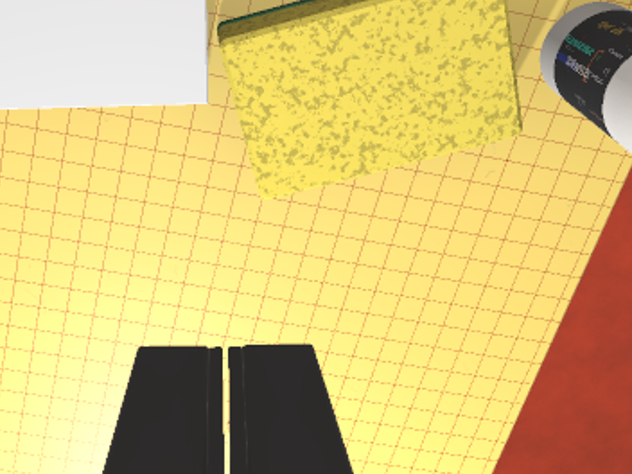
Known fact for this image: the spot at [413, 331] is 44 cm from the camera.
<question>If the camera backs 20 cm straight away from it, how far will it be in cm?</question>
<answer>64 cm</answer>
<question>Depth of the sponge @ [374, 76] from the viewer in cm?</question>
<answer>33.5 cm</answer>
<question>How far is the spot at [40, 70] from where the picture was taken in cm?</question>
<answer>31.2 cm</answer>
